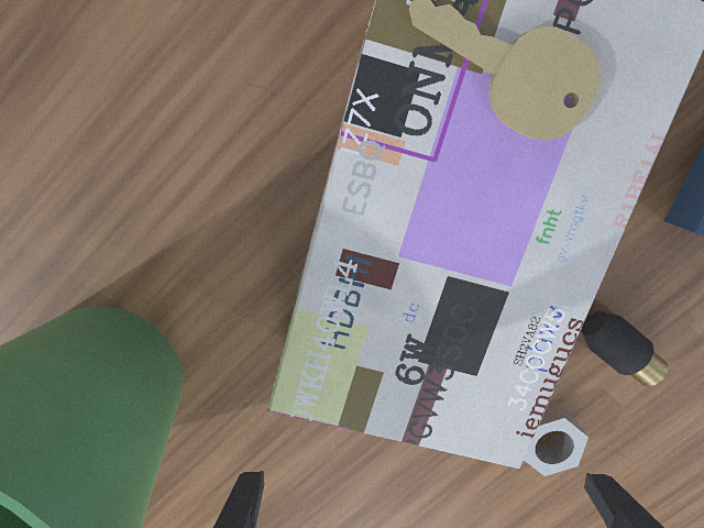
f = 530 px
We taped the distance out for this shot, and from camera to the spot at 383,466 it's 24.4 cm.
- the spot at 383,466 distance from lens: 24.4 cm
